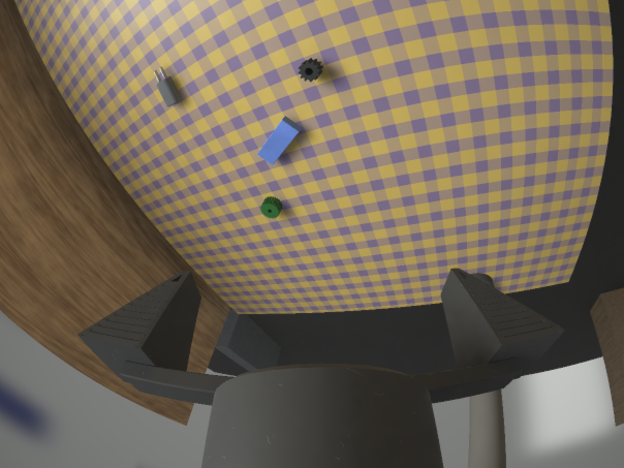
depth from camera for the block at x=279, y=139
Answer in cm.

Approximately 36.3cm

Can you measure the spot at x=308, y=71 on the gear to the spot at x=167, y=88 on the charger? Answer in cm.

Approximately 19.9cm

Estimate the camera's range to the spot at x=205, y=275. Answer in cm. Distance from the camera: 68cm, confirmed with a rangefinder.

68cm

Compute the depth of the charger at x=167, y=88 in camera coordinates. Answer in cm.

Approximately 33cm

